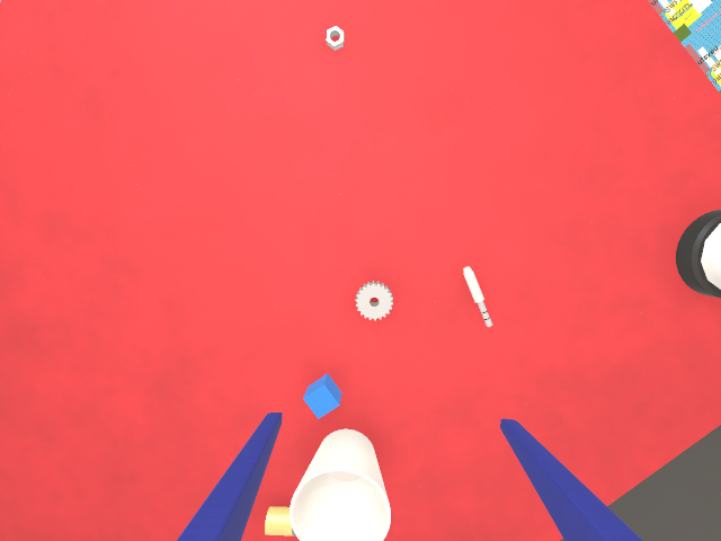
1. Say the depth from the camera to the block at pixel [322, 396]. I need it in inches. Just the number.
13.5
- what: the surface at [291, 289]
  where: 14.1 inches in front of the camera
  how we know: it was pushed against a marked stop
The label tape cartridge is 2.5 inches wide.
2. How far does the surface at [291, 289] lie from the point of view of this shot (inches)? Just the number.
14.1
